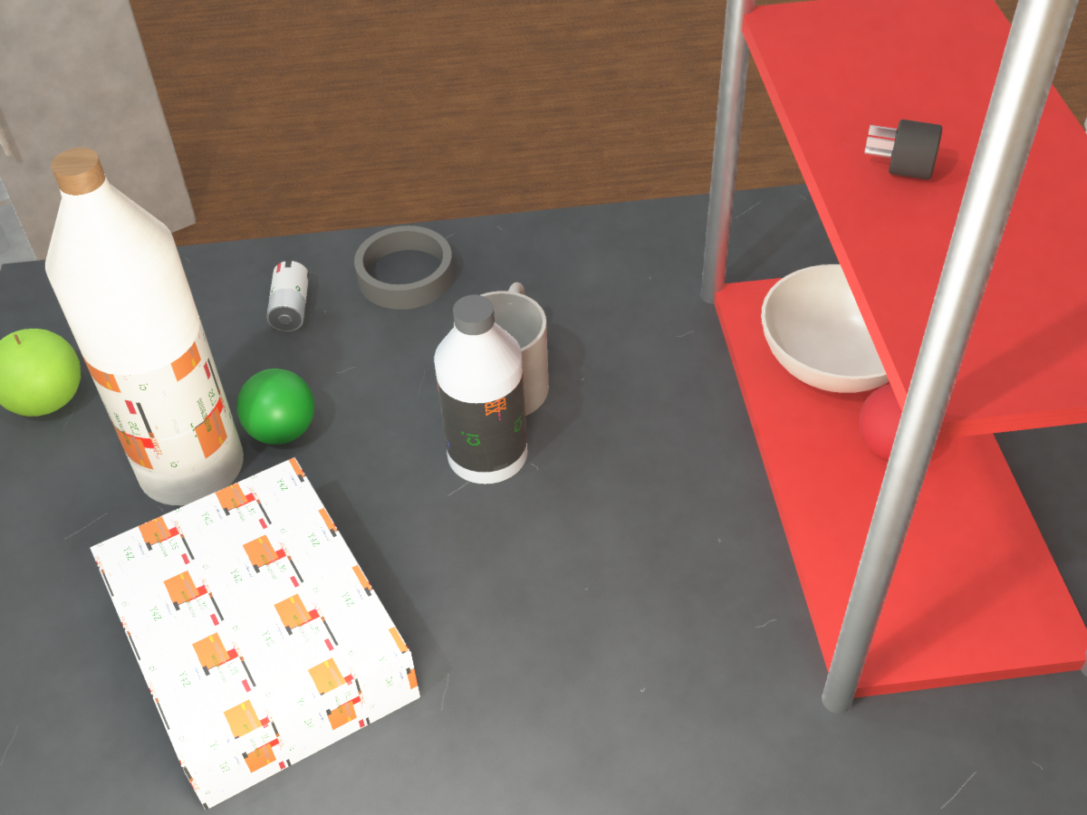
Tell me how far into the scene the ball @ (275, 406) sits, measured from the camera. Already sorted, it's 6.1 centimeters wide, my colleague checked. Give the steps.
Real span = 6.1 cm (given)
Endpoints: (237, 406), (313, 406)
Span in the image = 313 - 237 = 76 px
Focal length ≈ 1240 px
Distance = focal length * real span / span in the image = 1240 * 6.1 / 76 = 99.5 cm
